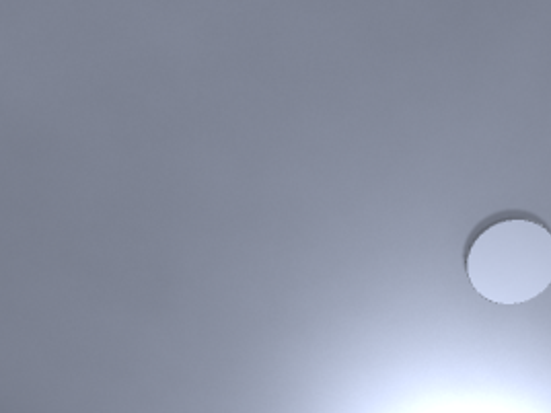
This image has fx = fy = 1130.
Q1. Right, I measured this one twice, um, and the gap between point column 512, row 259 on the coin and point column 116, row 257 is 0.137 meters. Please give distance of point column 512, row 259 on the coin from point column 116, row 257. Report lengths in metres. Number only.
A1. 0.137

